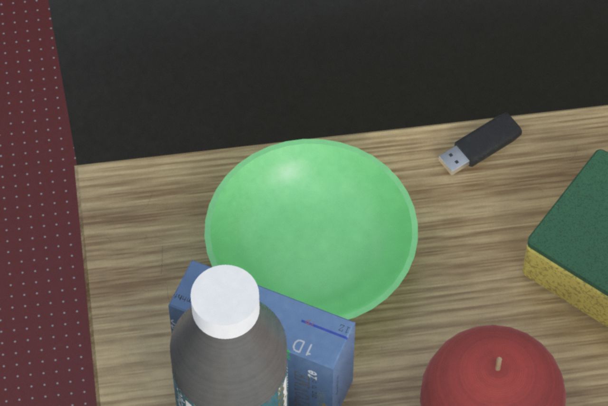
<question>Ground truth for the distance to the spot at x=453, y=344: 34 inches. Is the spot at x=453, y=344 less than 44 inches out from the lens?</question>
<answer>yep</answer>
